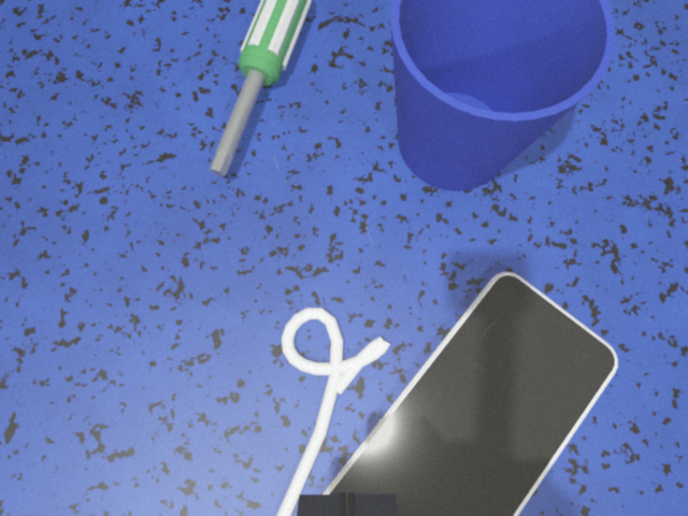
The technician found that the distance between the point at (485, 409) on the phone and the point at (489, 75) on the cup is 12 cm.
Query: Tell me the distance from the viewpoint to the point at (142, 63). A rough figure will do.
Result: 22 cm
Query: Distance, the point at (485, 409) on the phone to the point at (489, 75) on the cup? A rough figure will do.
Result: 12 cm
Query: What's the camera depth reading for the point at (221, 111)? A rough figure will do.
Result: 22 cm
